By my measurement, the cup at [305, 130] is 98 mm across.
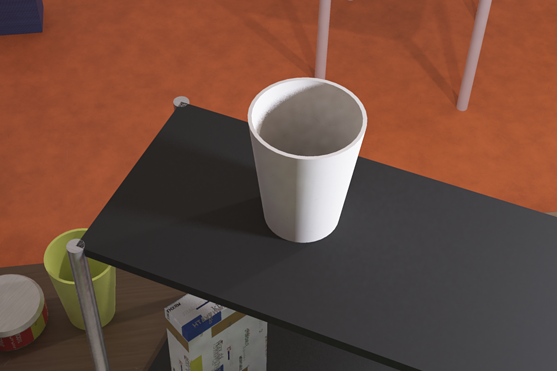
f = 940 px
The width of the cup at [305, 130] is 98 mm.
